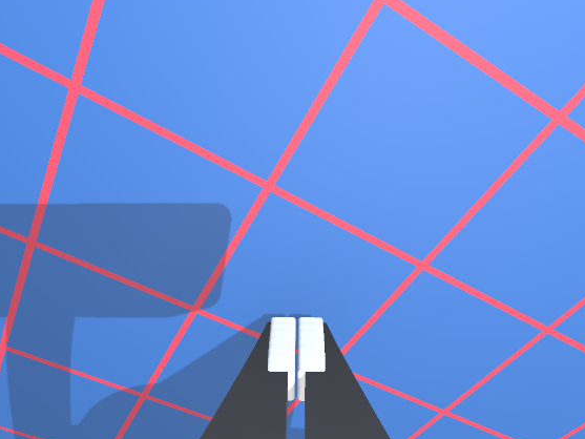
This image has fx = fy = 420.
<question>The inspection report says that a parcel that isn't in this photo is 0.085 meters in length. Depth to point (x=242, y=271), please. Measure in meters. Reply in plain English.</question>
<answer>It's about 0.12 meters away.</answer>
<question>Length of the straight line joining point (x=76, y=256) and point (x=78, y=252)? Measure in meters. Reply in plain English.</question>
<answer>My estimate is 0.002 meters.</answer>
